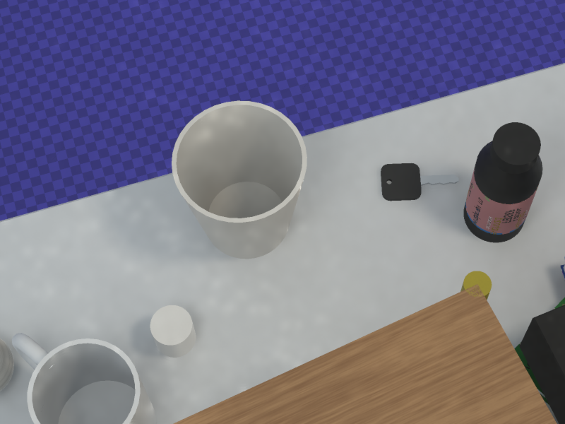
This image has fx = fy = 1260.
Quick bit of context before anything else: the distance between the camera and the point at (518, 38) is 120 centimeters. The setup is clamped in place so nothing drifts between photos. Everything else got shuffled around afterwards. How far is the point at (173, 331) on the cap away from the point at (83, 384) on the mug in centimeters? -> 5
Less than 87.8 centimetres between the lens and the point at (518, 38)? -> no
